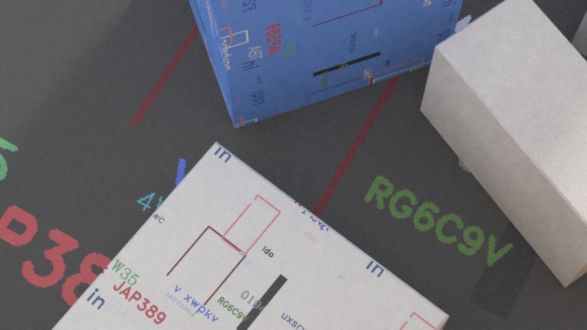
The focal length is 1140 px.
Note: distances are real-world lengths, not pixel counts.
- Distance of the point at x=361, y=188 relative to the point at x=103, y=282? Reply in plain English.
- Just about 8.6 centimetres.
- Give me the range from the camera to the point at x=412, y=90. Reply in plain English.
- 36.5 centimetres, roughly.
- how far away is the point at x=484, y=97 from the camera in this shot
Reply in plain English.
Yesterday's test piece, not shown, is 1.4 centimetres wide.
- Roughly 31.3 centimetres.
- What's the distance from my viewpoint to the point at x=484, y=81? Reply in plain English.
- The depth is 31.5 centimetres.
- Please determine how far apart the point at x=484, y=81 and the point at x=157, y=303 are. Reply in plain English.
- I'd say 11 centimetres.
